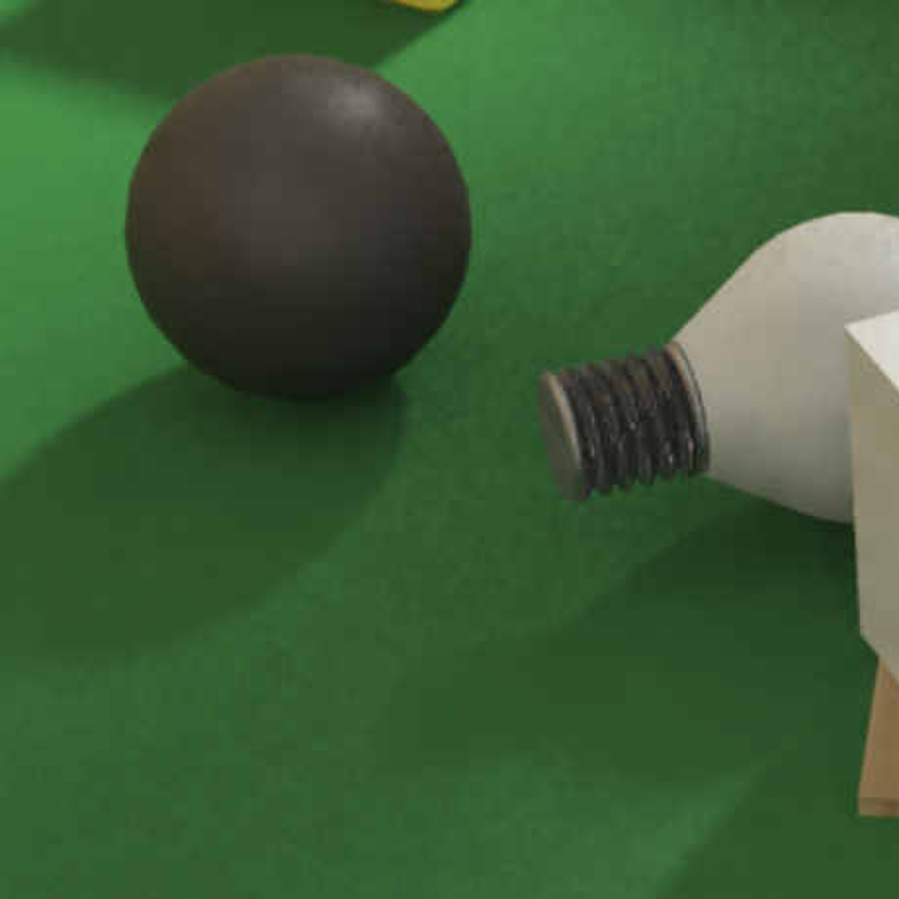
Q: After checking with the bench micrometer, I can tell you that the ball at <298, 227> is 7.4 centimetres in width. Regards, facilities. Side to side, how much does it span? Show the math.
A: Physical size = 7.4 cm, as given
There's nothing to calculate: the width is 7.4 cm.
